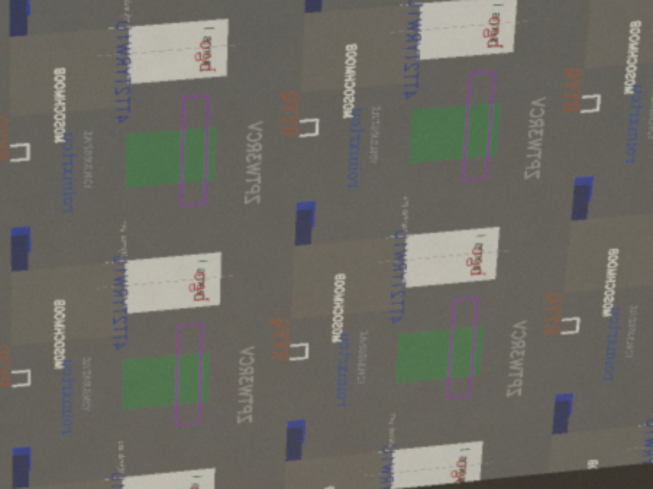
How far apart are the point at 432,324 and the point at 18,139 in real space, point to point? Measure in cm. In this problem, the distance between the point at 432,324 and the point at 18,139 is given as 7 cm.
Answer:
7 cm
